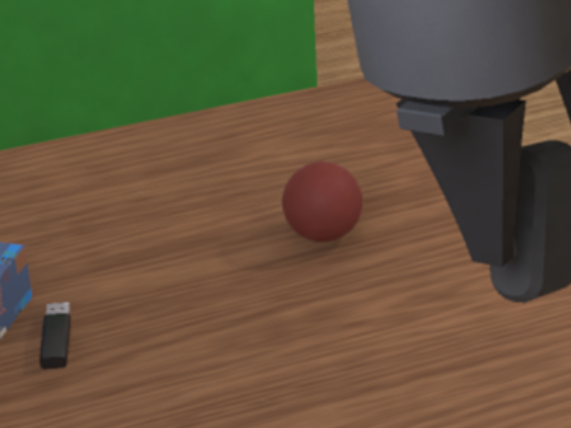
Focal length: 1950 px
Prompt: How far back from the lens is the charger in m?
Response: Looks like 0.535 m.

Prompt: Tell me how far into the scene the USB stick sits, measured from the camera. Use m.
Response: Its depth is about 1.031 m.

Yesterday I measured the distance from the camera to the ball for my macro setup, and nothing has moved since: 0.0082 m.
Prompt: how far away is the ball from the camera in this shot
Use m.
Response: Roughly 1.098 m. The 0.0082 m figure must have the wrong number or unit.

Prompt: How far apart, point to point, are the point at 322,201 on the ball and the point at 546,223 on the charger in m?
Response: approx 0.575 m

